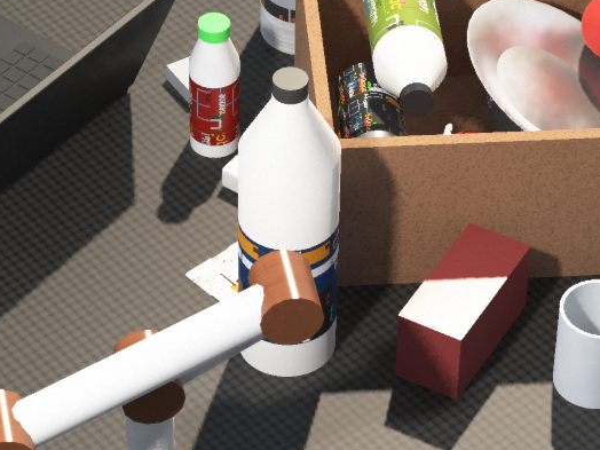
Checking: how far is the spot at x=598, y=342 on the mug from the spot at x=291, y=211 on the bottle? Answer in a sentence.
The 3D distance between the spot at x=598, y=342 on the mug and the spot at x=291, y=211 on the bottle comes to 1 foot.

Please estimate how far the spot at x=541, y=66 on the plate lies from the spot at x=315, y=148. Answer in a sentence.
From the spot at x=541, y=66 on the plate to the spot at x=315, y=148 it is 1.3 feet.

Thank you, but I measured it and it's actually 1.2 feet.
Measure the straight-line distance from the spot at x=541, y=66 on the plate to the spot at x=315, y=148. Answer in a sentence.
Going straight from the spot at x=541, y=66 on the plate to the spot at x=315, y=148 covers 1.2 feet.

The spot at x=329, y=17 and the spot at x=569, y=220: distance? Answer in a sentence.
Measured in 3D, the distance from the spot at x=329, y=17 to the spot at x=569, y=220 is 1.1 feet.

